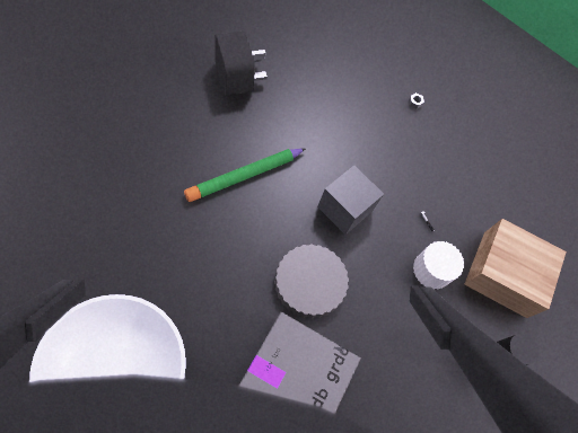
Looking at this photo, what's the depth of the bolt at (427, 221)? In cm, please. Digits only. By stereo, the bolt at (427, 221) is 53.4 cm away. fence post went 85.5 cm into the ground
53.4
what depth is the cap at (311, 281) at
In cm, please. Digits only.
48
